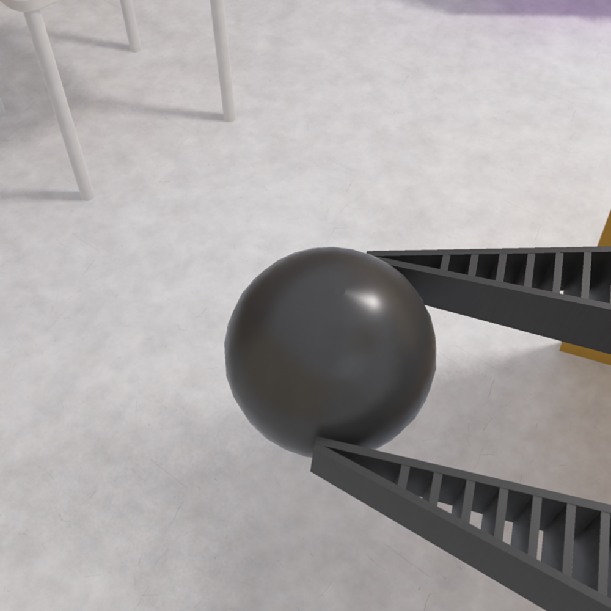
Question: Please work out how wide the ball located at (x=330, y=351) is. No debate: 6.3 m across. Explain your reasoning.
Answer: 6.3 m can't be right, so I'll go by the picture.
Depth: about 24.6 cm
Edge pixels: (225, 363), (435, 337)
Size in the image = sqrt((435 - 225)^2 + (363 - 337)^2) = 212 px
Focal length: about 820 px
Real size = depth * size in the image / focal length = 24.6 * 212 / 820 = 6.4 cm
